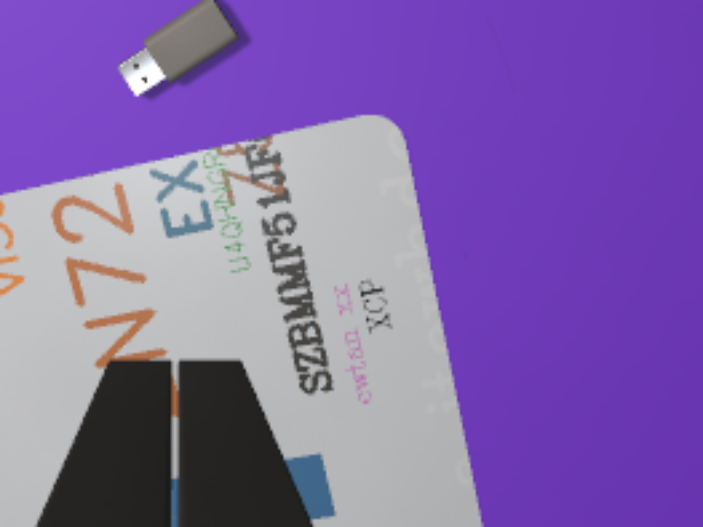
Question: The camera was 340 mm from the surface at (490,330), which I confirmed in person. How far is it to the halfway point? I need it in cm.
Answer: 17 cm.

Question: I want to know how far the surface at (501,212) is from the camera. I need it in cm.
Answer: About 32.7 cm.

